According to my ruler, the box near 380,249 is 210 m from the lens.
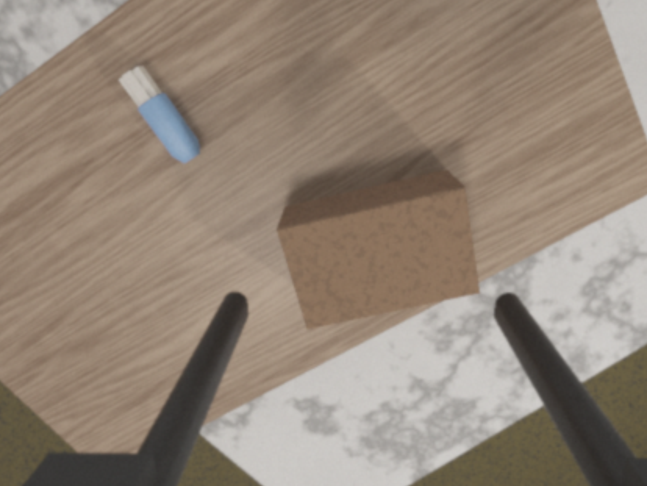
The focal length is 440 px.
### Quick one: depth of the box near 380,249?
210 m can't be right. It looks like about 212 mm.

